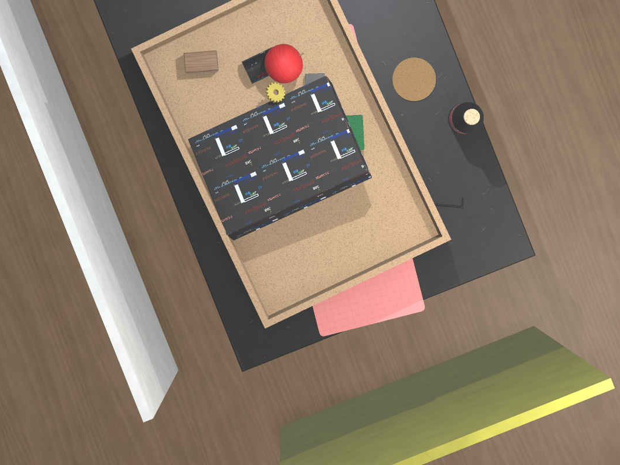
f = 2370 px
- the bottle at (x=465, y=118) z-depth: 447 cm
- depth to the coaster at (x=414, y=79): 469 cm
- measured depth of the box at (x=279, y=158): 459 cm
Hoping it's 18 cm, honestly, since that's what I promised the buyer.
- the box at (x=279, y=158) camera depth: 459 cm
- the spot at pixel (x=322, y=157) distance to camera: 457 cm
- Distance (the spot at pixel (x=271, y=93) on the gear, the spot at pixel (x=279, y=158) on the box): 13 cm
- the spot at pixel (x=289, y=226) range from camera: 470 cm
